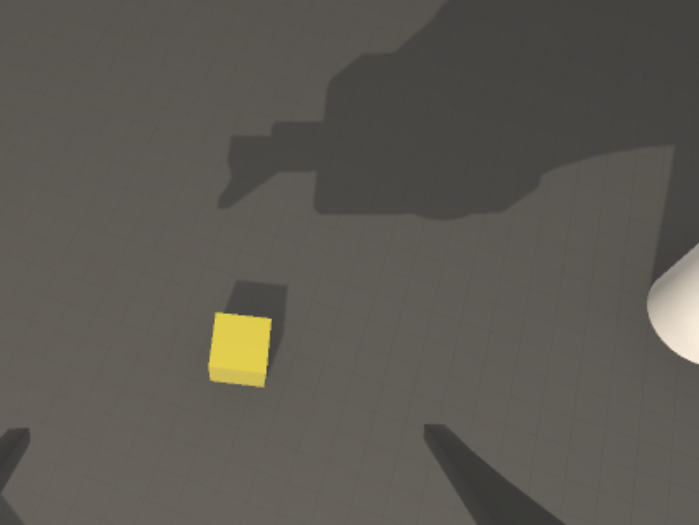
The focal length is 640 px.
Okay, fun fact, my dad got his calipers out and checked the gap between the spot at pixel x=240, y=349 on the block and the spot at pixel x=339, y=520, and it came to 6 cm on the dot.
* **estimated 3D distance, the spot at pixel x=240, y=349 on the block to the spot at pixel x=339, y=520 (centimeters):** 6
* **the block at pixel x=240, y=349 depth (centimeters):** 20
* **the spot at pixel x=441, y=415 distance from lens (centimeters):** 22
